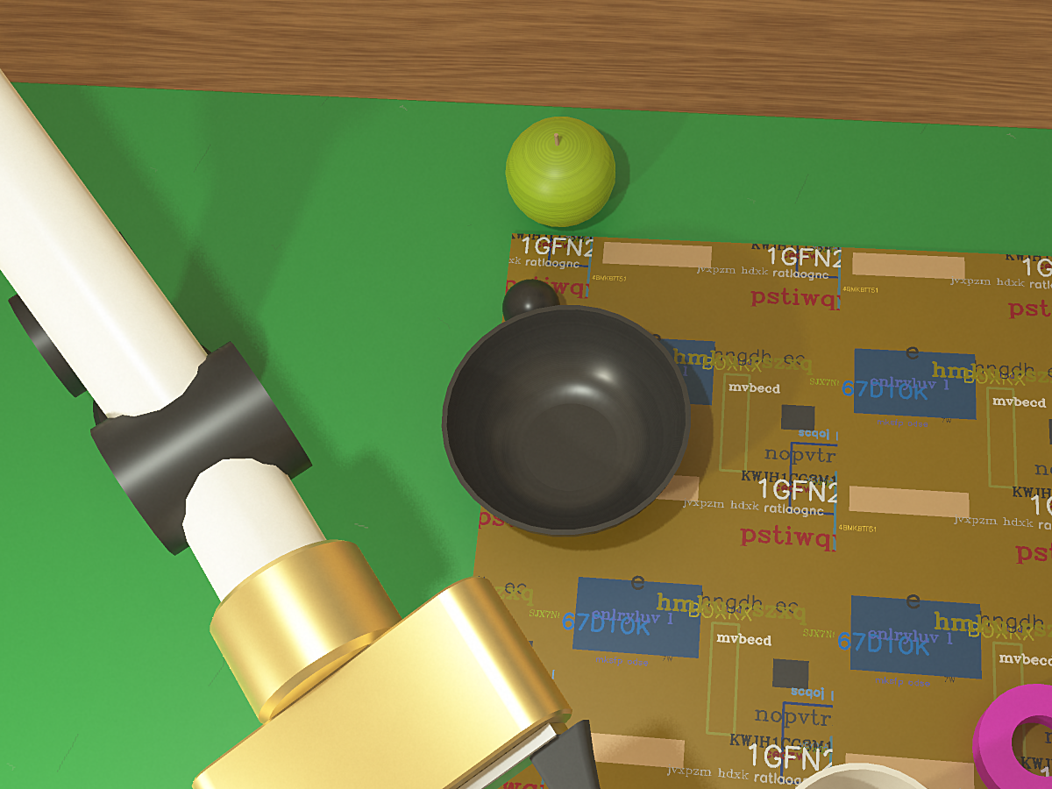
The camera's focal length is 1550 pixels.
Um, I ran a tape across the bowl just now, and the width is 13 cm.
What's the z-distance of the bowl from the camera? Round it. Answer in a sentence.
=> The camera is 86 cm from the bowl.
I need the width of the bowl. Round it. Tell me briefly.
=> 13 cm wide.
